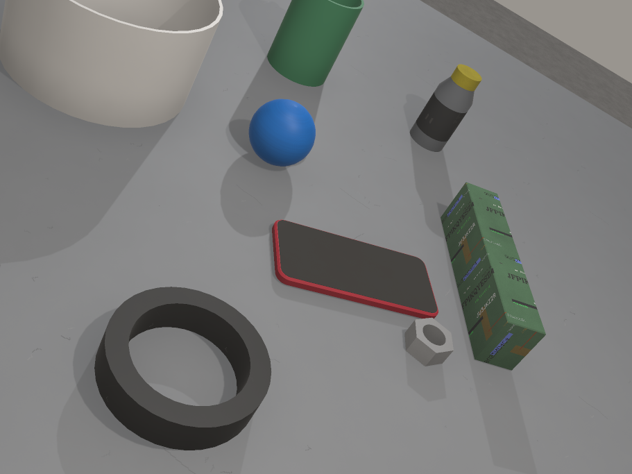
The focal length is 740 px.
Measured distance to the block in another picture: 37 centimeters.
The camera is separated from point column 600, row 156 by 103.9 centimeters.
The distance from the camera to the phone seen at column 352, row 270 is 59.9 centimeters.
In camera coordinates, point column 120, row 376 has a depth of 41.5 centimeters.
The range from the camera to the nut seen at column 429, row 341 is 56.2 centimeters.
